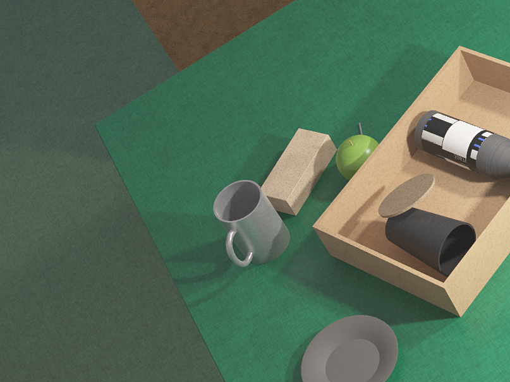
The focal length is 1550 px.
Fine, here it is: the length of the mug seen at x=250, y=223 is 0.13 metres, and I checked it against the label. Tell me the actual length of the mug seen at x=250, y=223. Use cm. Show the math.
Real span = 13.0 cm (given)
So the length is 13.0 cm.
